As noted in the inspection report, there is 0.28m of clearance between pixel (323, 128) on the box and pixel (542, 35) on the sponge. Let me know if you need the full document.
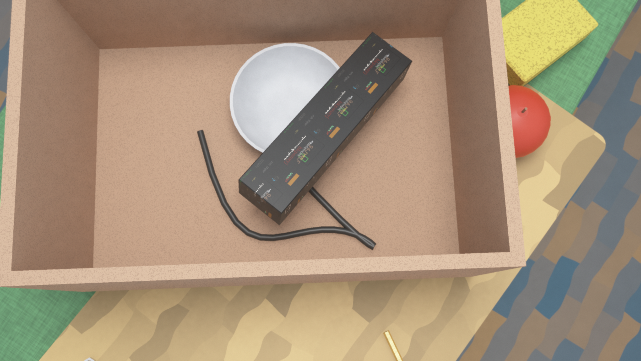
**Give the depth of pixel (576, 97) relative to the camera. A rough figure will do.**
0.75m

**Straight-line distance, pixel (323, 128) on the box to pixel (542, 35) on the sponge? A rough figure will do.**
0.28m

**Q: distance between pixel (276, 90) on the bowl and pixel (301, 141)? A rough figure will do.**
0.13m

